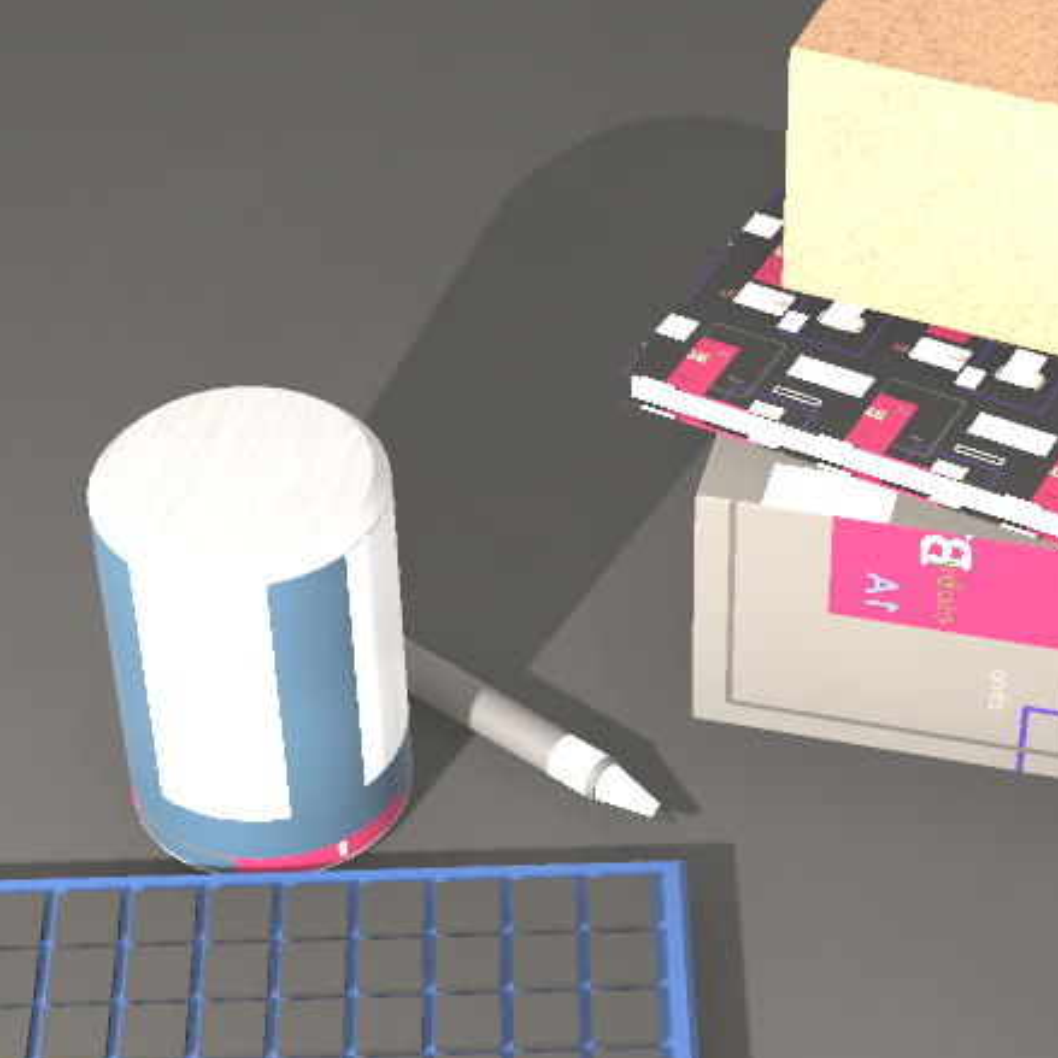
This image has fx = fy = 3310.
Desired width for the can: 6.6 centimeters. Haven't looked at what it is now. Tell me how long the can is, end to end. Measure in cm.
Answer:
12.3
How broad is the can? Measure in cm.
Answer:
7.2
